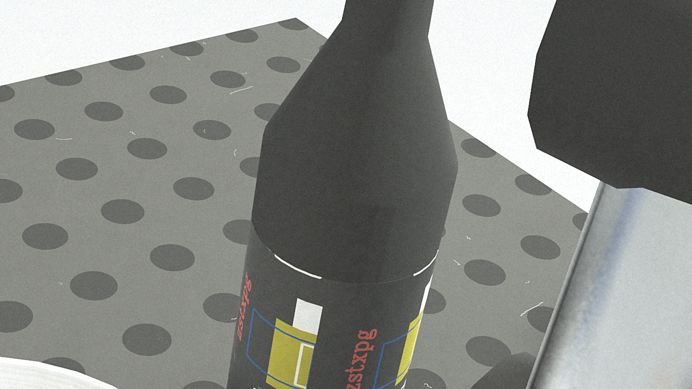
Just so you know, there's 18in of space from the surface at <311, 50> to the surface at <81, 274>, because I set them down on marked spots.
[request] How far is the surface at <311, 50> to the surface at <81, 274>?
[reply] 18in
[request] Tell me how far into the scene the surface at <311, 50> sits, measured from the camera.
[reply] 51.7in
